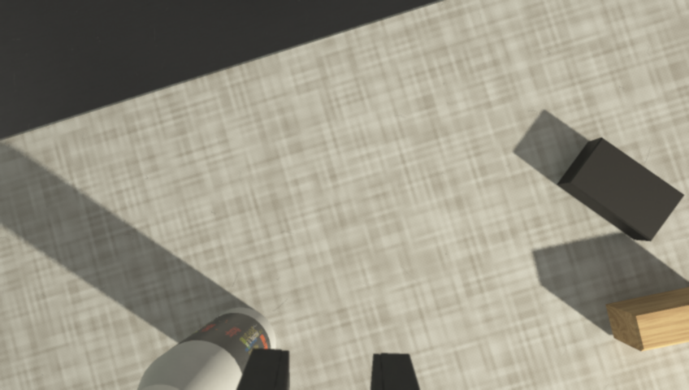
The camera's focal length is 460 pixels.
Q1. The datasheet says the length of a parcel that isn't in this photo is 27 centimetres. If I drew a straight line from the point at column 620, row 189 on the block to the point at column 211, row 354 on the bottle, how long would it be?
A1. 22.8 centimetres

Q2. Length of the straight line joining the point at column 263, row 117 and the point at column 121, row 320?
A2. 15.2 centimetres

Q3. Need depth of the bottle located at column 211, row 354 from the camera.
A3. 19.1 centimetres

